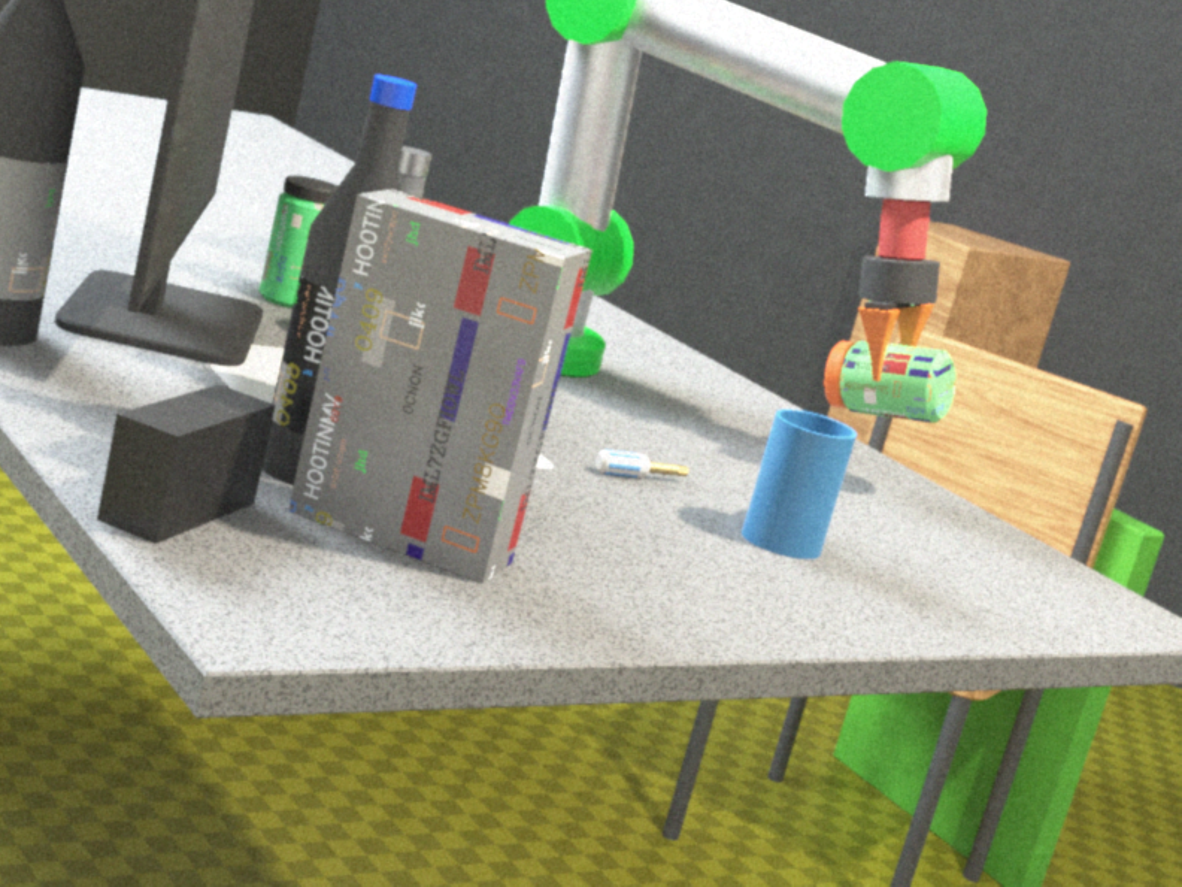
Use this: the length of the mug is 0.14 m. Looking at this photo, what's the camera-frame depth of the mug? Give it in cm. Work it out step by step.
Real size = 14.0 cm (from the question)
Edges: (777, 552), (818, 415)
Size in the image = √((818 − 777)² + (552 − 415)²) = 143 px
Focal length ≈ 1910 px
Depth = focal length × real size ÷ size in the image = 1910 × 14.0 ÷ 143 = 187.0 cm
